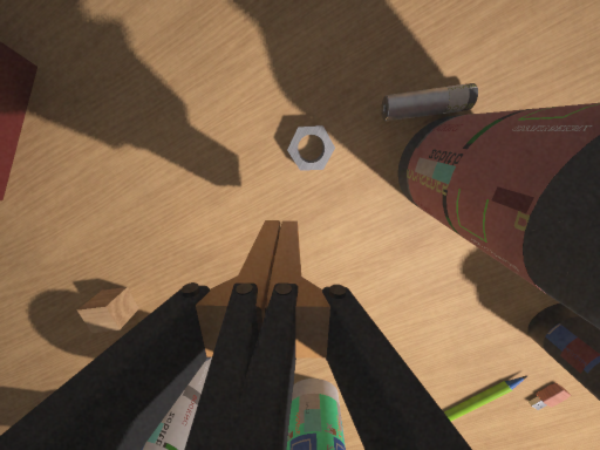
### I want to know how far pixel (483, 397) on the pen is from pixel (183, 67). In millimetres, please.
395 mm

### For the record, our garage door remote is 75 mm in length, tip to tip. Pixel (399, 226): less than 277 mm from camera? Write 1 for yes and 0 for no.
1

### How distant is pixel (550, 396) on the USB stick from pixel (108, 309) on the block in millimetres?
425 mm

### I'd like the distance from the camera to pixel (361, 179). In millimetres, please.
164 mm

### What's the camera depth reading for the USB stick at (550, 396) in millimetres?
238 mm

